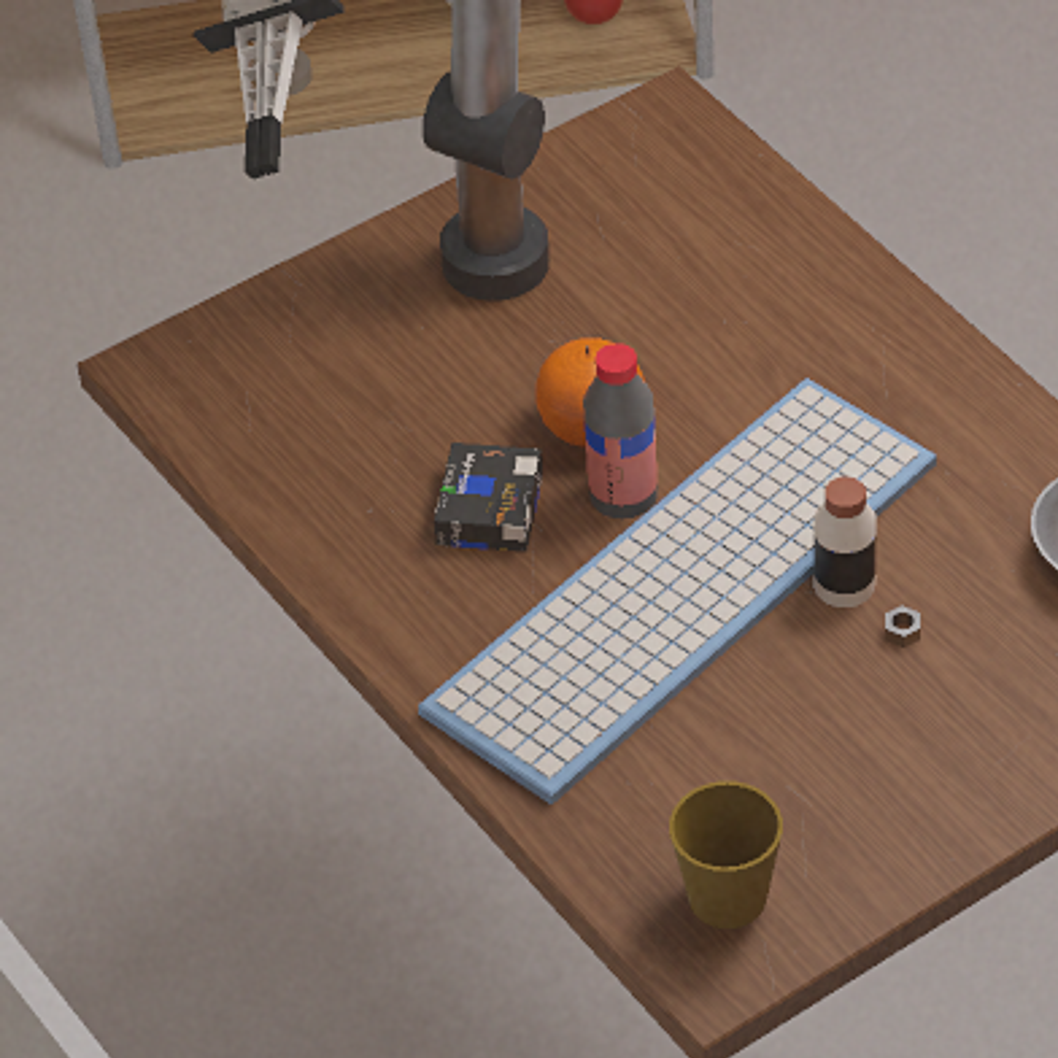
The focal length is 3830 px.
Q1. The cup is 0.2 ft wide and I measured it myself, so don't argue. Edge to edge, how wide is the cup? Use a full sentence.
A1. The cup measures 0.2 ft across.

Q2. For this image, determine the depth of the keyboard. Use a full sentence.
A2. The distance between the lens and the keyboard is 8.4 ft.

